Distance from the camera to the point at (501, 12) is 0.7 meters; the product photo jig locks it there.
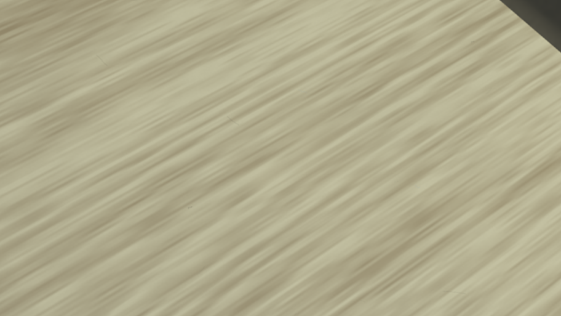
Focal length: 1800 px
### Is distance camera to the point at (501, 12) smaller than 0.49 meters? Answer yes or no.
No

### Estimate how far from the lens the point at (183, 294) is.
Approximately 0.55 meters

